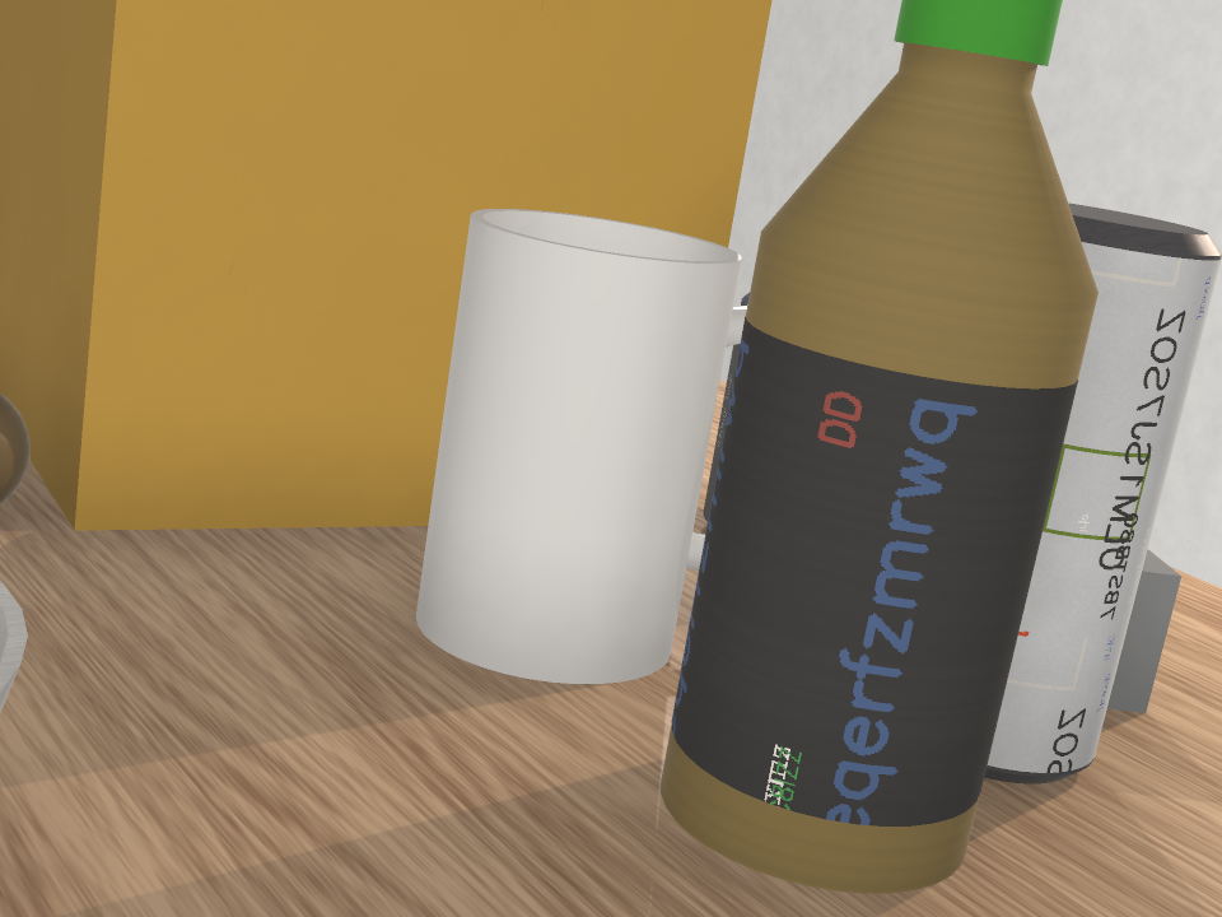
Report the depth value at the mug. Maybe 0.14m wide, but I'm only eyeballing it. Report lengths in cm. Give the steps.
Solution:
Real size ~ 6.6 cm
Edges: (442, 431), (703, 467)
Apparent size = sqrt((703 - 442)**2 + (467 - 431)**2) = 263 px
Focal length ~ 1650 px
Distance from the camera = focal length * real size / apparent size = 1650 * 6.6 / 263 = 41.4 cm
